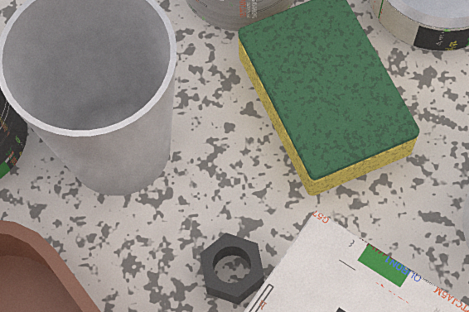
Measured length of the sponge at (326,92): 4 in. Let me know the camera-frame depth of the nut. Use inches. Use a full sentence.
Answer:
The distance between the lens and the nut is 19 in.
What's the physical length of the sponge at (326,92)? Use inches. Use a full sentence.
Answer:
The true length of the sponge at (326,92), not its pixel size, is 4 in.
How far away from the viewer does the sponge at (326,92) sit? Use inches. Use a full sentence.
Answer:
The range from the camera to the sponge at (326,92) is 19 in.
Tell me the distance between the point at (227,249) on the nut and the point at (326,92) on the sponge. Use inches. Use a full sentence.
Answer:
As the crow flies, the point at (227,249) on the nut to the point at (326,92) on the sponge is 4 in.
